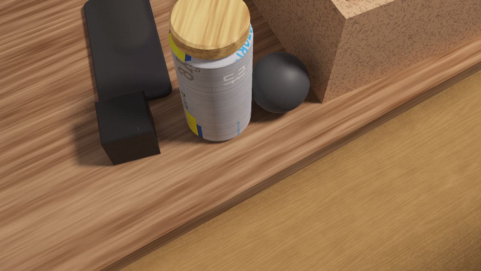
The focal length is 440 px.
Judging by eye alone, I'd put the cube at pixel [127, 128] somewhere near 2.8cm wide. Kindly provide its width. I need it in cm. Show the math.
Distance: about 38.5 cm
Opposite edges: (99, 134), (153, 122)
Size in pixels = sqrt((153 - 99)^2 + (134 - 122)^2) = 55 px
Real size = distance * size in pixels / focal length = 38.5 * 55 / 440 = 4.8 cm
